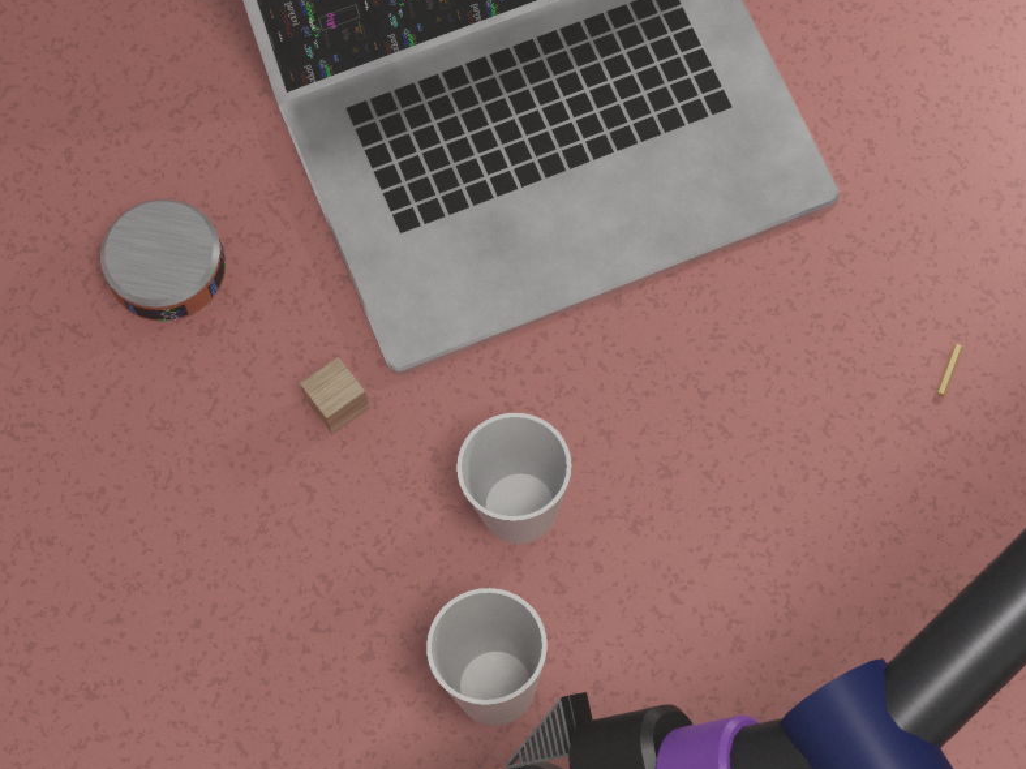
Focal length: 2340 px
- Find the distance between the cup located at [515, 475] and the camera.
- 5.4 ft
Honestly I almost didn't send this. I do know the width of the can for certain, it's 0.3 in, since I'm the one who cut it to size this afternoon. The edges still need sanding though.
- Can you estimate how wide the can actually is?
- That 0.3 in doesn't fit this picture. I'd estimate 0.3 ft.
